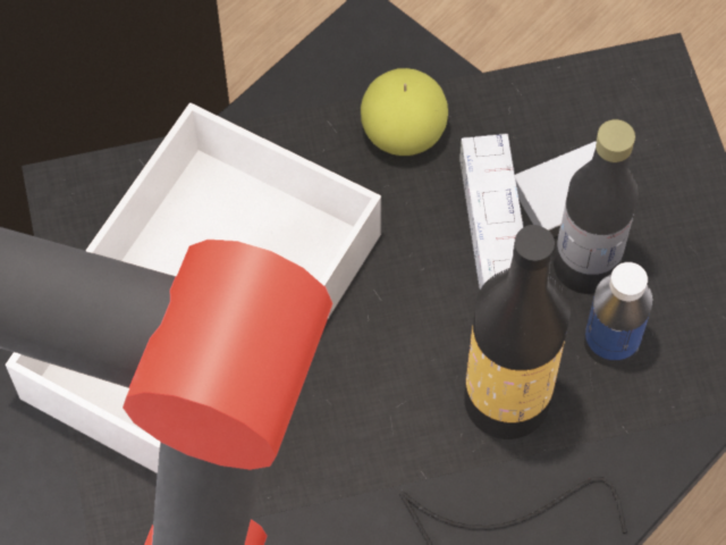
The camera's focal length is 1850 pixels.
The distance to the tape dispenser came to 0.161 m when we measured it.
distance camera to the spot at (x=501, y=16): 2.872 m
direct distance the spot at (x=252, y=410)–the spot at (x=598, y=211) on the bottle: 0.668 m
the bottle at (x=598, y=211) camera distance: 1.561 m
